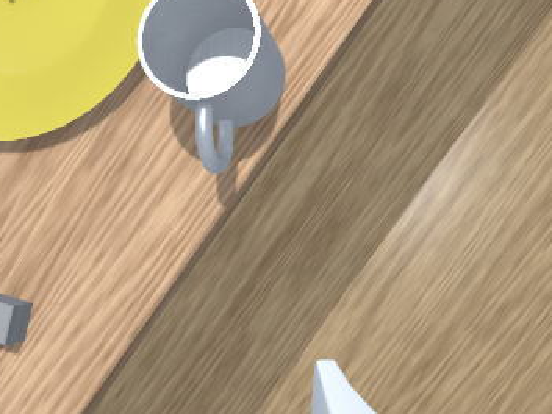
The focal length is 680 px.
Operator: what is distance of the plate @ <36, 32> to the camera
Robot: about 18.9 inches
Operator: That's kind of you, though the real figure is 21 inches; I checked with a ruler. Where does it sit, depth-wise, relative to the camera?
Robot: 21 inches
